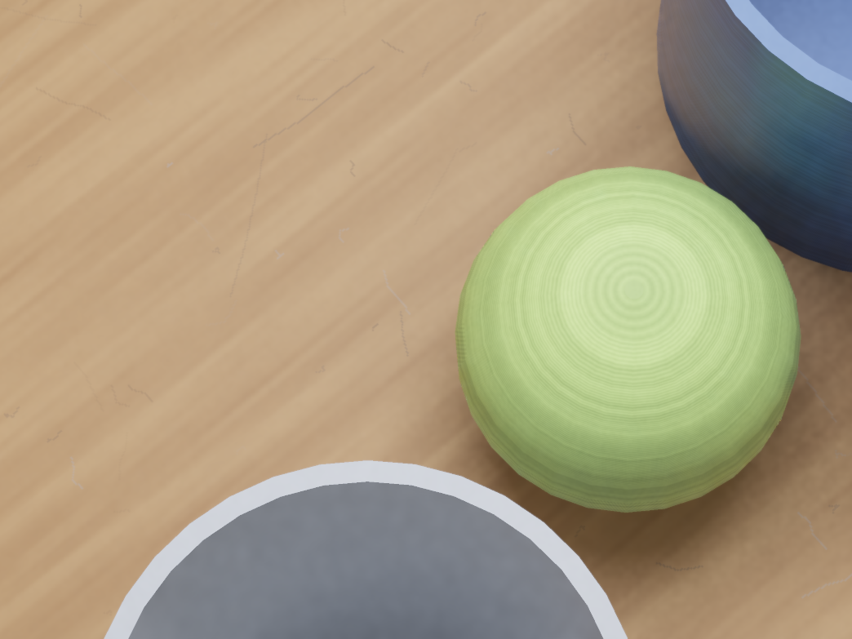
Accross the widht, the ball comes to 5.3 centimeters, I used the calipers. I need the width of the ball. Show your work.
Physical size = 5.3 cm (from the question)
So the width is 5.3 cm.
